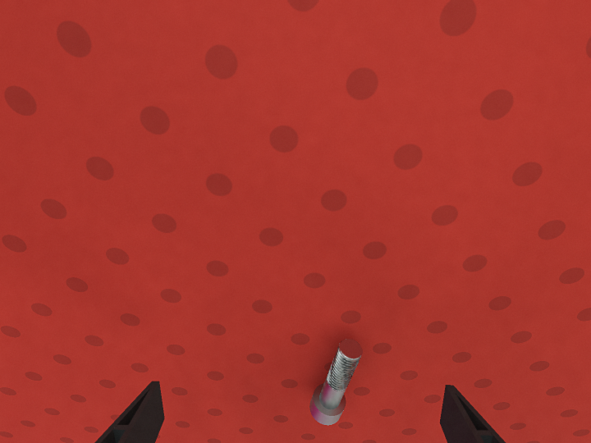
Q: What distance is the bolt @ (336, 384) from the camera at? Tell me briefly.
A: 15.5 centimetres from the camera.
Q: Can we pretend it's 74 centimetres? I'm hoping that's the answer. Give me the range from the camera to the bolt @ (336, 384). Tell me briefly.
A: I'd say 15.5 centimetres.
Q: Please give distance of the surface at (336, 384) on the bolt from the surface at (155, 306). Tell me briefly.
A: approx 8.1 centimetres
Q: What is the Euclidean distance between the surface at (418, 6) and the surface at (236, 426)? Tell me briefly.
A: Just about 21.4 centimetres.
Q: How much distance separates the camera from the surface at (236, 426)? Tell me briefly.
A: Approximately 20.6 centimetres.
